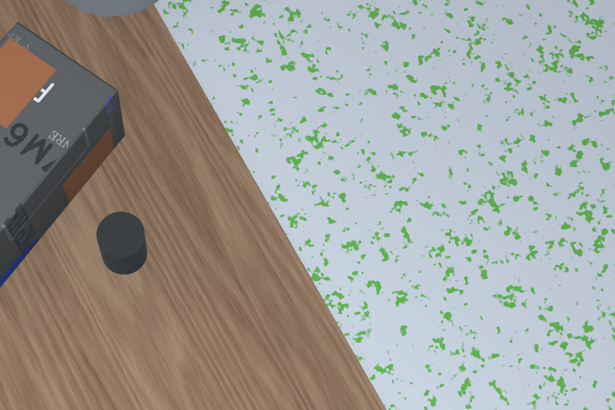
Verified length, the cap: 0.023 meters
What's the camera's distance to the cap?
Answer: about 0.351 meters
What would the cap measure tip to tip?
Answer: 0.023 meters
